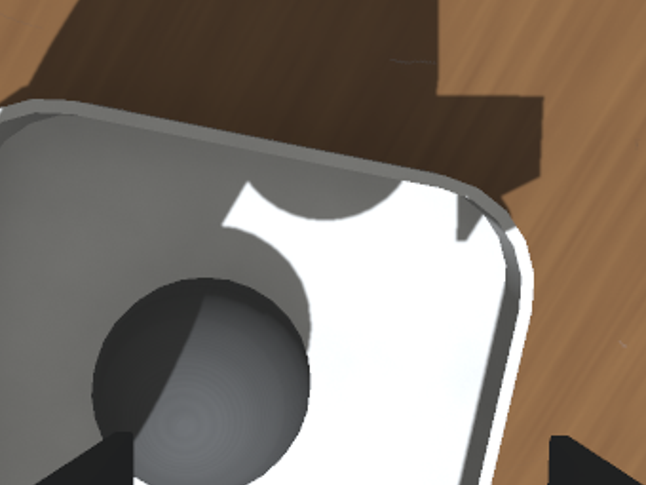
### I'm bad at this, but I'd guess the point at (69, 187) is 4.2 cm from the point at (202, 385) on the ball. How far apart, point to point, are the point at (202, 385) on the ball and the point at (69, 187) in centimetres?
approx 9.9 cm

